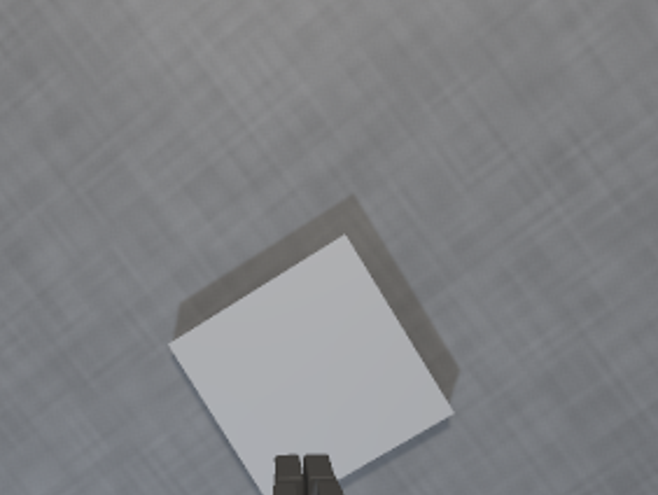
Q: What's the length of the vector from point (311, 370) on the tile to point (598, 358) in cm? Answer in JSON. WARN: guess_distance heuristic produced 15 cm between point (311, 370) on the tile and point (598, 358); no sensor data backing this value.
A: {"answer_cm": 13.4}
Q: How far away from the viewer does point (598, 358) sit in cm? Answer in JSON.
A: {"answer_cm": 24.8}
